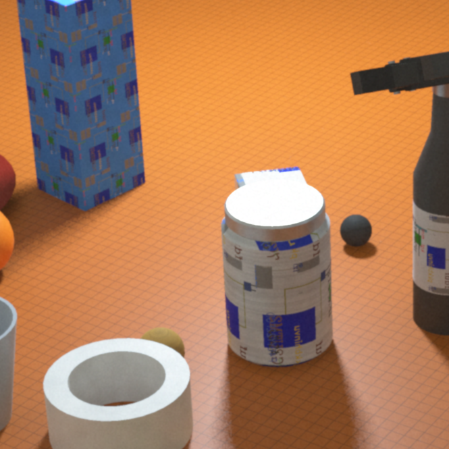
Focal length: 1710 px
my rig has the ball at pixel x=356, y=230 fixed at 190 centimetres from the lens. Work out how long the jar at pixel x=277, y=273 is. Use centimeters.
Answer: 19 centimetres
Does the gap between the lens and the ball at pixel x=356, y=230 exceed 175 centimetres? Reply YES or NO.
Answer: YES
